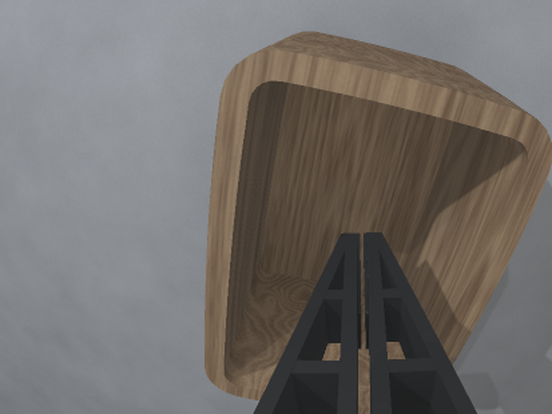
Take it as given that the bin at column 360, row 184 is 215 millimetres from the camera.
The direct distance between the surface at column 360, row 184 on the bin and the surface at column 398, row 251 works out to 48 millimetres.
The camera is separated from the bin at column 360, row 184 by 215 millimetres.
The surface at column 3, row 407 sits 461 millimetres from the camera.
